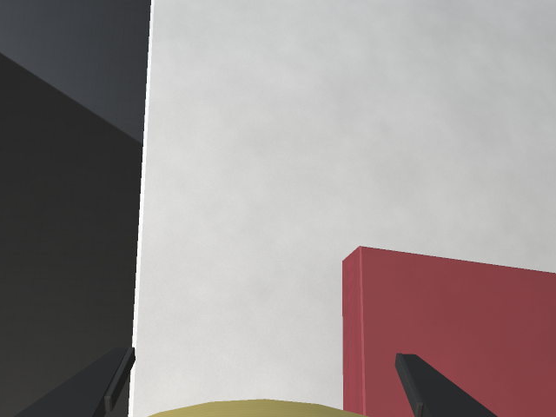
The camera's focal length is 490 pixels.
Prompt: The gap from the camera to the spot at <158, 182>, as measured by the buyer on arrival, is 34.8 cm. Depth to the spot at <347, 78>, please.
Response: 43.1 cm.

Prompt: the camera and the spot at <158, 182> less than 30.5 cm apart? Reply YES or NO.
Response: NO

